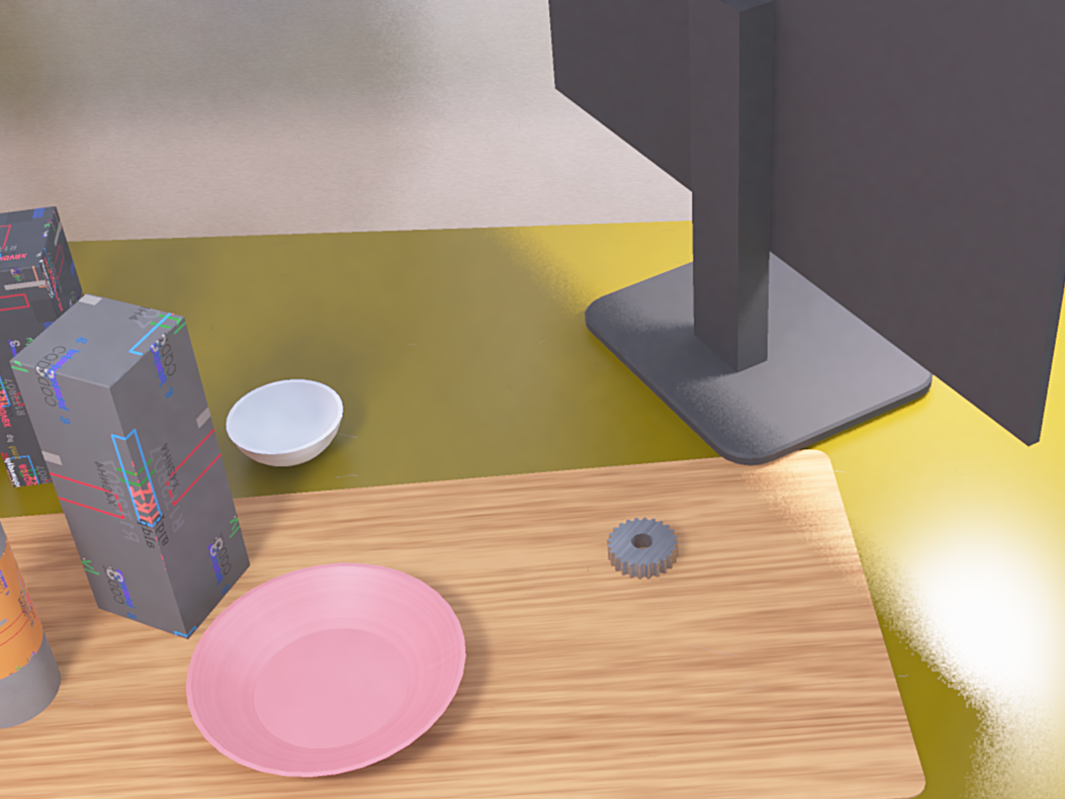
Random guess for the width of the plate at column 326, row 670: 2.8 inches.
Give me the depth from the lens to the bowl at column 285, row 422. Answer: 43.6 inches.
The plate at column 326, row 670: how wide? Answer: 6.3 inches.
